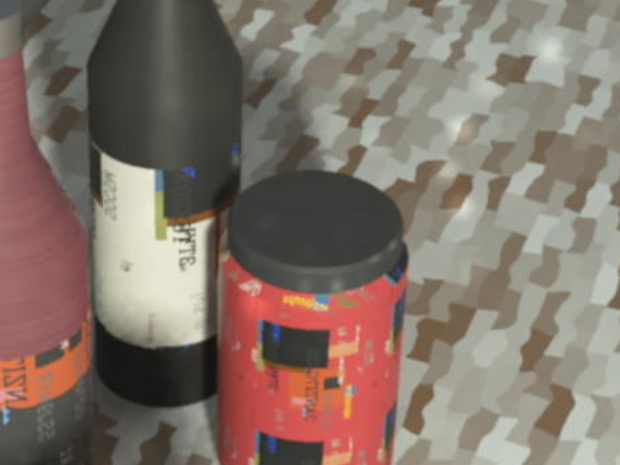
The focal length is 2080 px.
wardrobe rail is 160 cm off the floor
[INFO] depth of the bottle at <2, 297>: 85.6 cm
